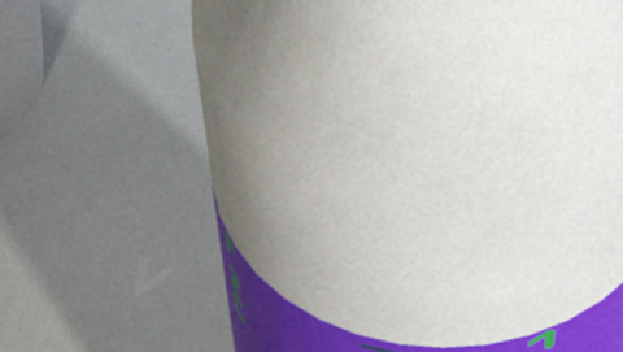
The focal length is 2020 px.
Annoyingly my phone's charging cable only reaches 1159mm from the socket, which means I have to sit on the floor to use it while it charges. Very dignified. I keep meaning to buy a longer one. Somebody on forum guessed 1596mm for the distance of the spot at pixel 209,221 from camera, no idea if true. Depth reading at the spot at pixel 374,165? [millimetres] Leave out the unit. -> 279
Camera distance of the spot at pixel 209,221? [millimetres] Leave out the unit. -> 514
